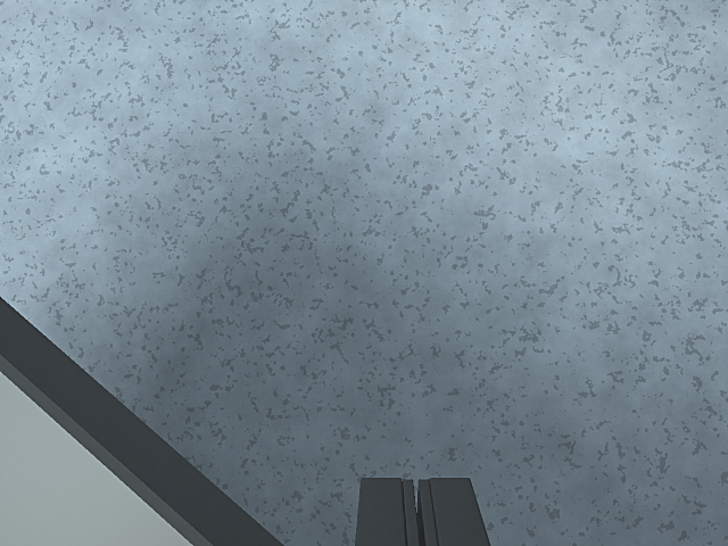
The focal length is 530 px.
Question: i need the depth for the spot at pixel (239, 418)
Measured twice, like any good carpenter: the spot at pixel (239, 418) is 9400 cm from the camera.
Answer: I think there's been a mix-up: it looks like 72.5 cm, not 9400 cm.

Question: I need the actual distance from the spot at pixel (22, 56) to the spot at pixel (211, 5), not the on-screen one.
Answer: around 30.4 cm

